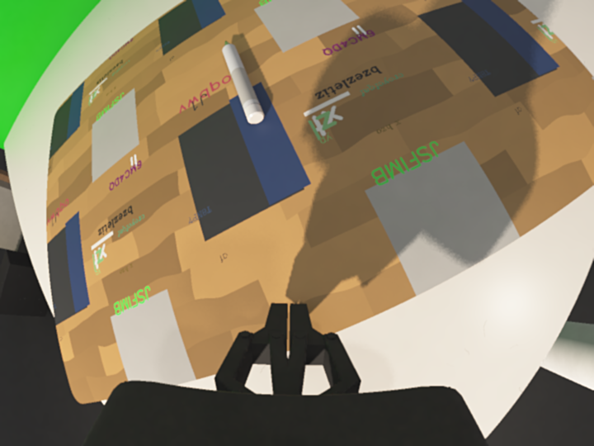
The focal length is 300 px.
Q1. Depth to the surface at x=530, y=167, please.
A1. Roughly 6 inches.

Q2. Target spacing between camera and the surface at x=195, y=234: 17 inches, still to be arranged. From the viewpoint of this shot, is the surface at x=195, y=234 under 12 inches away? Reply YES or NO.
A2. YES.

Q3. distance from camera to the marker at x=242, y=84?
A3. The camera is 9 inches from the marker at x=242, y=84.

